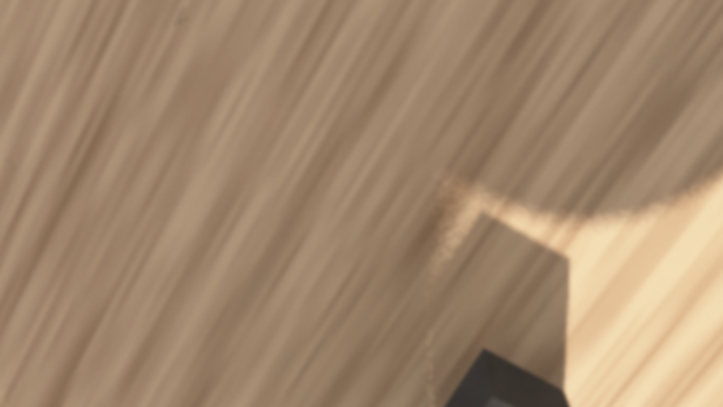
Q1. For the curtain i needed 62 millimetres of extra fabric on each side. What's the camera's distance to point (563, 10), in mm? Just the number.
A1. 137

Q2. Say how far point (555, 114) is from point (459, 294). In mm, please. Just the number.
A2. 40

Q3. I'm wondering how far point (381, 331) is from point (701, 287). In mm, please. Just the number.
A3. 63

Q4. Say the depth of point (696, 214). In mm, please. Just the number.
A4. 145

